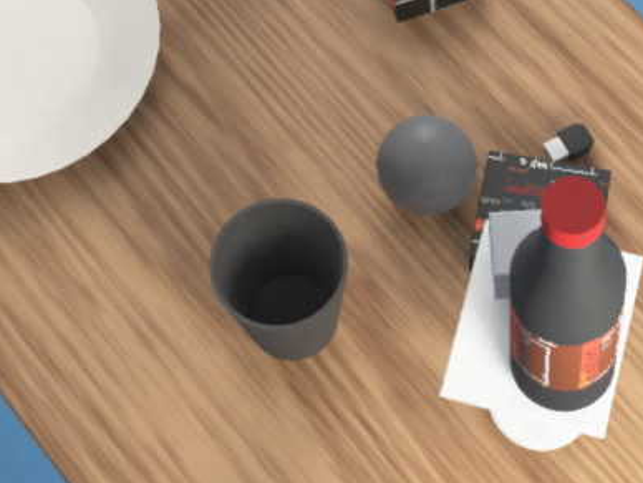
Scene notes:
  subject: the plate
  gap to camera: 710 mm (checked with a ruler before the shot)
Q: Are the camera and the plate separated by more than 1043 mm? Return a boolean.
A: False
